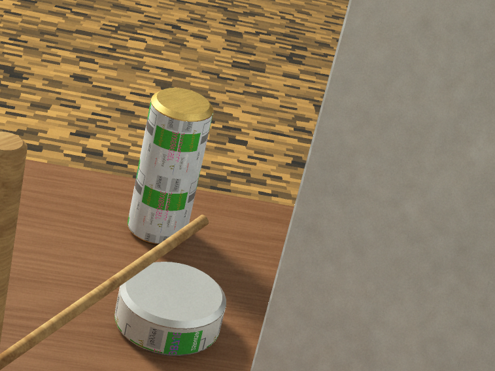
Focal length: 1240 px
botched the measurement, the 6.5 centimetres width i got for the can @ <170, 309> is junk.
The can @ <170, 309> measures 8.3 centimetres across.
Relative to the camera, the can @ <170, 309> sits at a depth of 95.9 centimetres.
